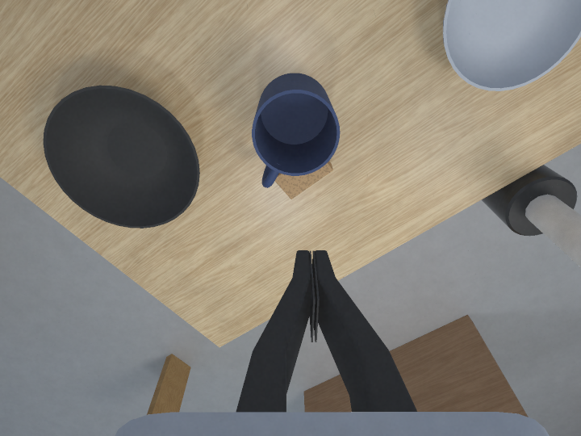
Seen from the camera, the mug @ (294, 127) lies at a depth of 43.3 cm.
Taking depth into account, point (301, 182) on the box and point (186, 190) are 14.3 cm apart.
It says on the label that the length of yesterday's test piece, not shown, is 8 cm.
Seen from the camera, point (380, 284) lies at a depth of 140.5 cm.
